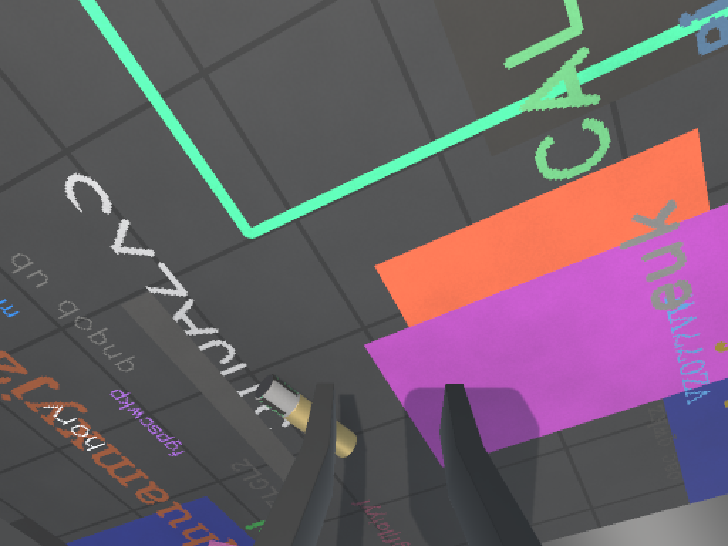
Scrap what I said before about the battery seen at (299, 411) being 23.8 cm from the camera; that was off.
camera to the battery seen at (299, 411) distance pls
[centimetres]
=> Depth: 18.4 cm.
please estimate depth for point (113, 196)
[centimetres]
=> It's 14.9 cm away.
